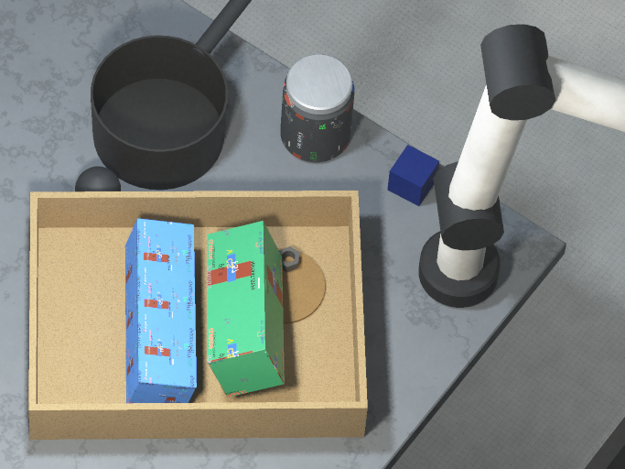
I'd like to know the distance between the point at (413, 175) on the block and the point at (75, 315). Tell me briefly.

1.5ft

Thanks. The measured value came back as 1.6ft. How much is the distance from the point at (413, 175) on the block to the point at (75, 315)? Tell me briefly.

Straight line: 1.6ft.

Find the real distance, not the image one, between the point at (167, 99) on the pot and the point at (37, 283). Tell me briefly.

1.1ft

